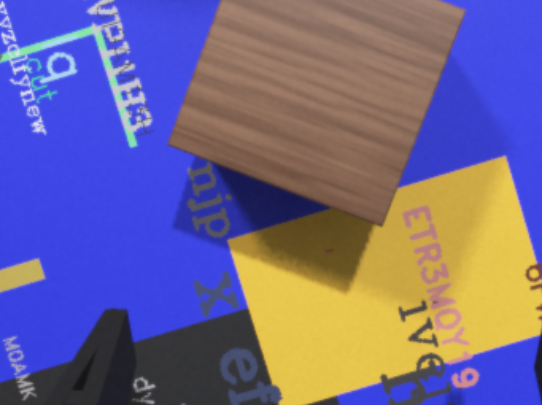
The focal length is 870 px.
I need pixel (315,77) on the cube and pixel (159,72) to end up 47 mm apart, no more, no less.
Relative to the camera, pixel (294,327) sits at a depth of 197 mm.
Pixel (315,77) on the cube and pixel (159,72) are 54 mm apart.
